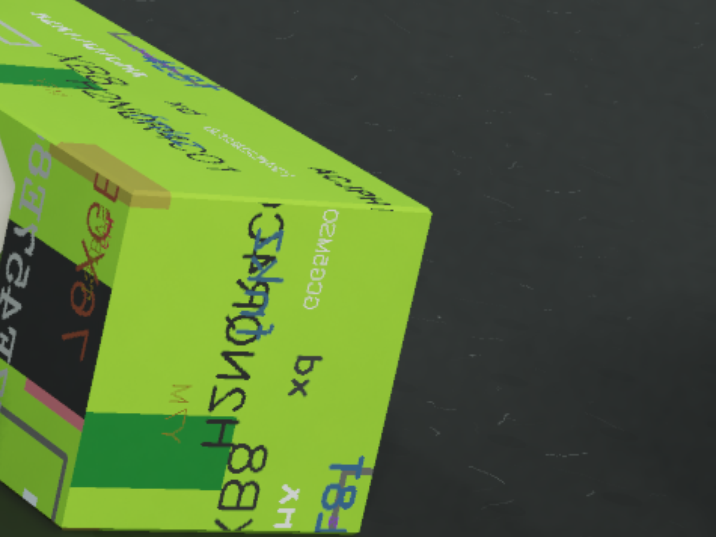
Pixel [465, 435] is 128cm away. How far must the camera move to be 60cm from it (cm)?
68cm

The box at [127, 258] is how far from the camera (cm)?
111.2cm

